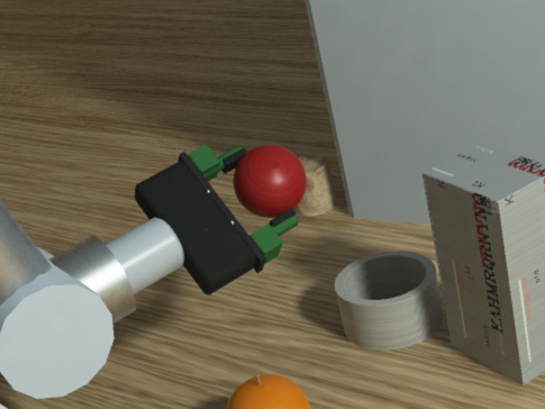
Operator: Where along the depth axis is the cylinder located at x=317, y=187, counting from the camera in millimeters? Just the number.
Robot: 1228
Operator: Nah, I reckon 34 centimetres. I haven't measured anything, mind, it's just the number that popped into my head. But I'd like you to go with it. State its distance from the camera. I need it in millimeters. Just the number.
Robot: 1228
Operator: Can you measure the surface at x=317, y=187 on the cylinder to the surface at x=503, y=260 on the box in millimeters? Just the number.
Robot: 413
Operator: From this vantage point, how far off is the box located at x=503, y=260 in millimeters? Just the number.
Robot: 841
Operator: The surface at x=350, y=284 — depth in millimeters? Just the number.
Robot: 1021
